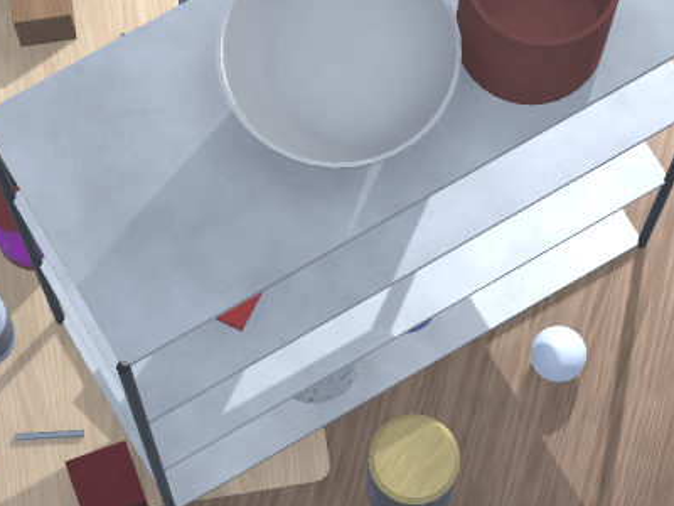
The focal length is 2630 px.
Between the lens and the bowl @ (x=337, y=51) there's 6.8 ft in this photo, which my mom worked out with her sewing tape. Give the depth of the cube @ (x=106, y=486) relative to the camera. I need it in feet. roughly 8.5 ft
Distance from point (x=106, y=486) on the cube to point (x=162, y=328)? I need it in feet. roughly 2 ft
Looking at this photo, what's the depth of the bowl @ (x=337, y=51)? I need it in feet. 6.8 ft
